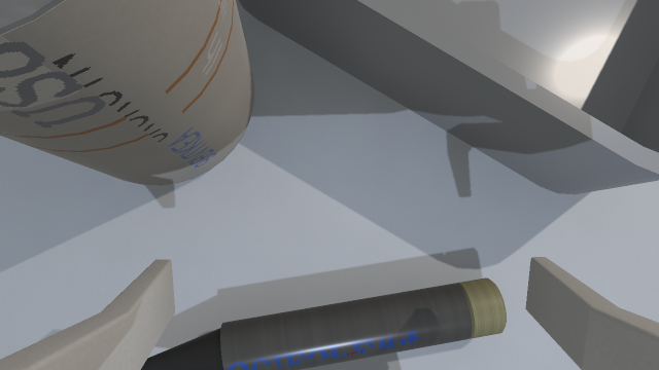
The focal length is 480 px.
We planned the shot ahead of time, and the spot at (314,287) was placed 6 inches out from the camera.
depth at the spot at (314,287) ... 6 inches
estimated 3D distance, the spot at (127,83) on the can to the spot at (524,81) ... 3.6 inches
